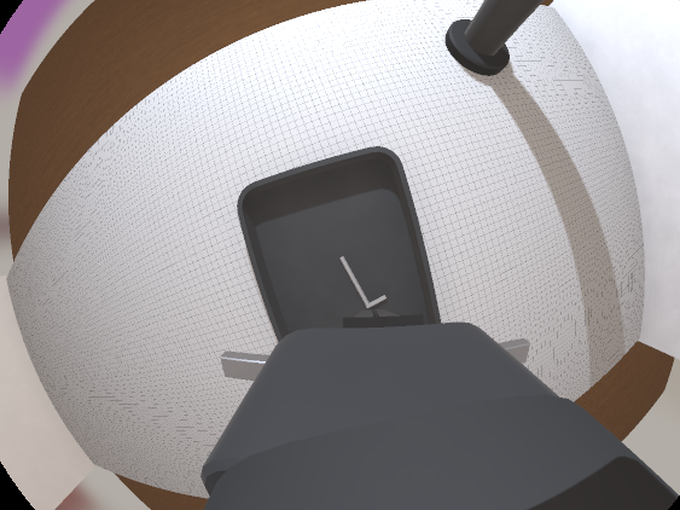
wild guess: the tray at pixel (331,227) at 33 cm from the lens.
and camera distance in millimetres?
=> 259 mm
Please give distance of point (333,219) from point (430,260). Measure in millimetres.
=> 111 mm
